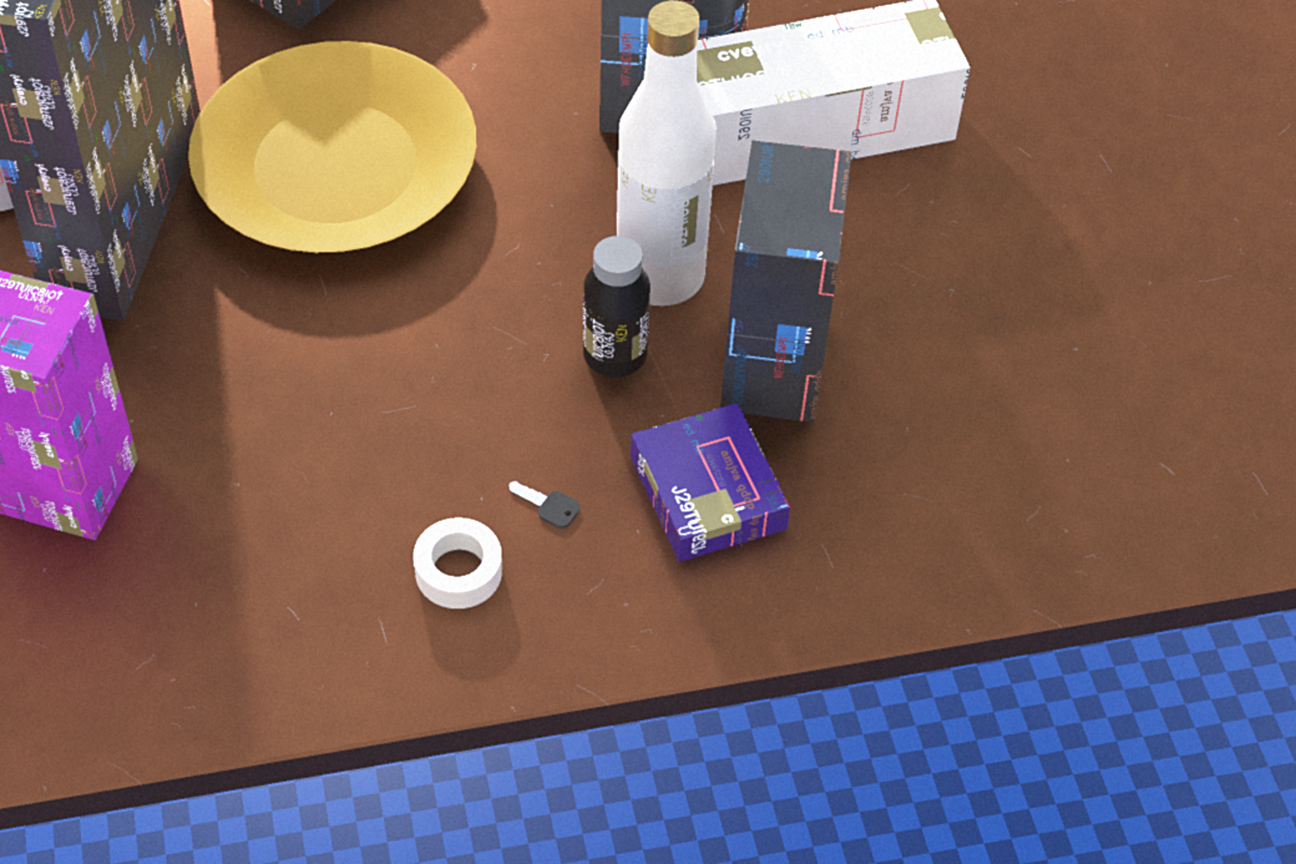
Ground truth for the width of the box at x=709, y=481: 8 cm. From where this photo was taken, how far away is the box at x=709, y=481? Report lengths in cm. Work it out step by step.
Physical size ≈ 8.0 cm (from the question)
Endpoints: (653, 507), (763, 456)
Apparent size = √((763 - 653)² + (507 - 456)²) = 121 px
Focal length ≈ 2180 px
Depth = focal length · physical size / apparent size = 2180 · 8.0 / 121 = 144.1 cm
